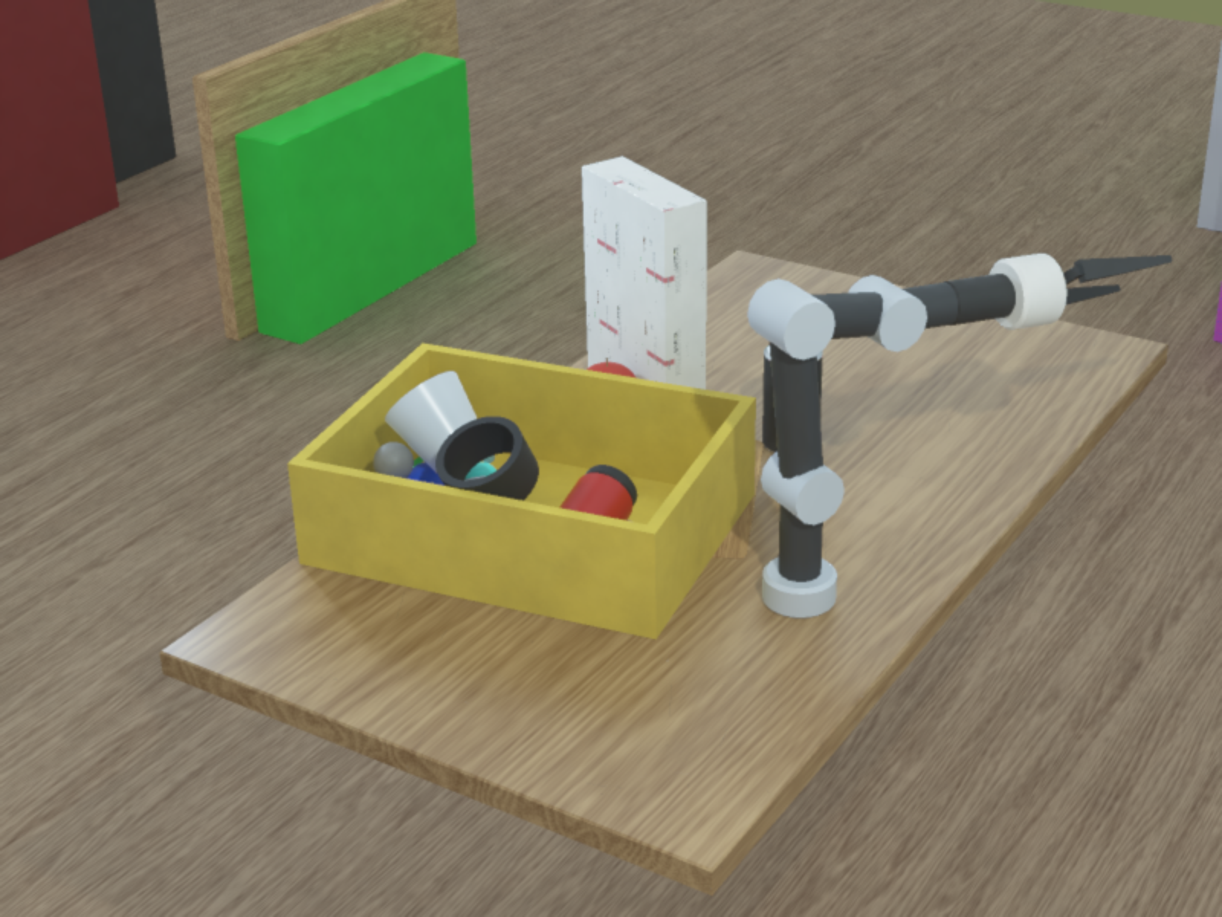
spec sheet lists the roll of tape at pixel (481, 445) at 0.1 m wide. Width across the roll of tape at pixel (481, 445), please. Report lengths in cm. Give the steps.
Real size = 10.0 cm (given)
There's nothing to calculate: the width is 10.0 cm.
